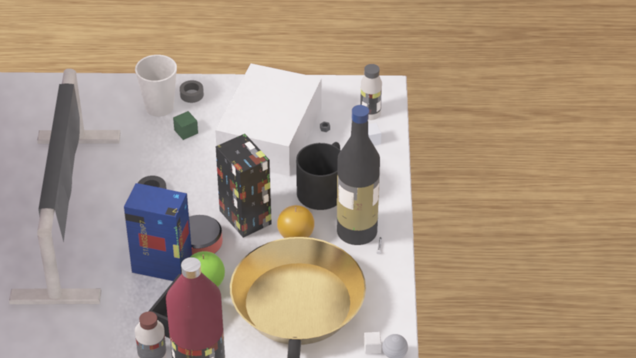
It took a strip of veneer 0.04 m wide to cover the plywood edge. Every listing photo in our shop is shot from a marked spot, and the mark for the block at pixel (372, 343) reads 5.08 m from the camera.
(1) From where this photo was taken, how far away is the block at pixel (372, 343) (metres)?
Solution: 5.08
